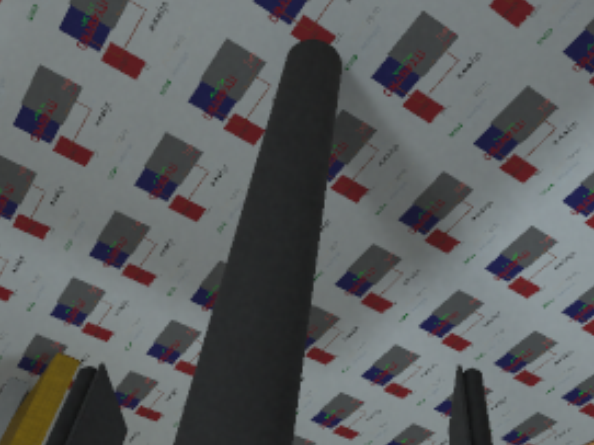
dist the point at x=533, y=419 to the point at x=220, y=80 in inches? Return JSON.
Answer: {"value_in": 45.1}
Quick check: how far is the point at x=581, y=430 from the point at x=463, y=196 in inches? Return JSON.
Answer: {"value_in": 33}
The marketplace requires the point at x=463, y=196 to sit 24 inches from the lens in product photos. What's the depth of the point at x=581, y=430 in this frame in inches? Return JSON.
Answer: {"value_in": 62.7}
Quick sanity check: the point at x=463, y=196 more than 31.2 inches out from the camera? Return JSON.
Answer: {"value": true}
